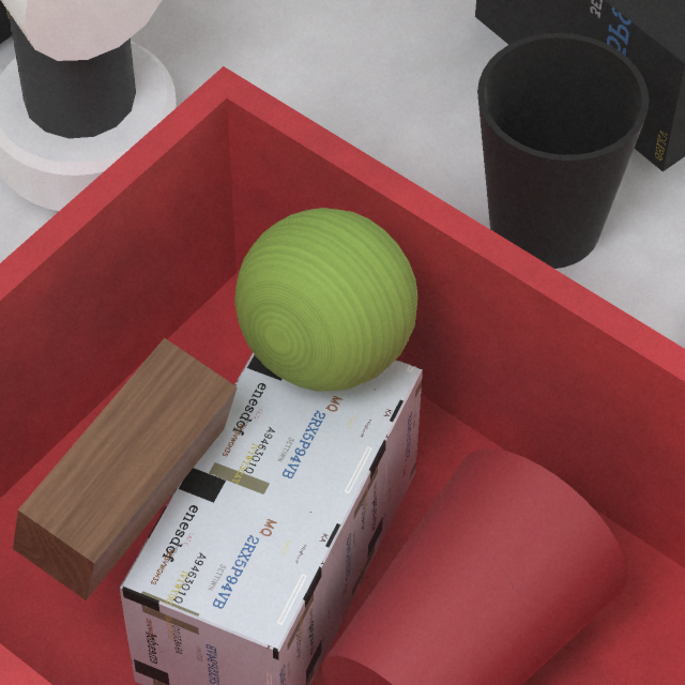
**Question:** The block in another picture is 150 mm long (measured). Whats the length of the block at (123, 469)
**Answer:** Approximately 95 mm.

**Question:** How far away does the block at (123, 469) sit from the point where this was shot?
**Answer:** Around 749 mm.

